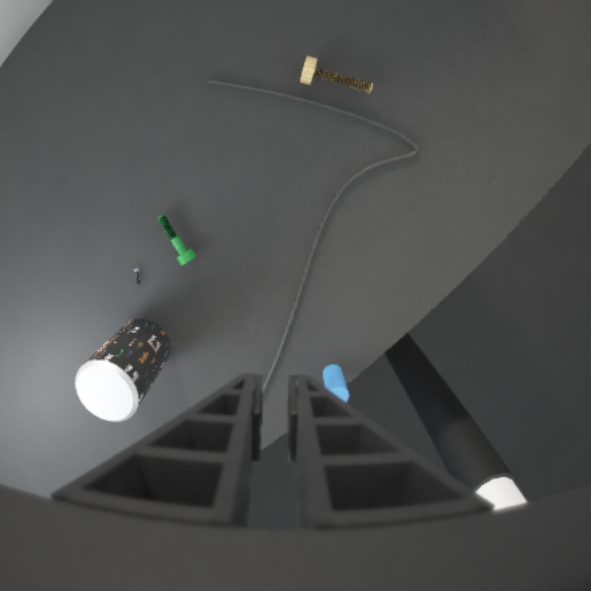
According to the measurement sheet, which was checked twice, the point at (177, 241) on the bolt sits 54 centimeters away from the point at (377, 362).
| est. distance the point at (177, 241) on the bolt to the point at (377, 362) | 54 centimeters |
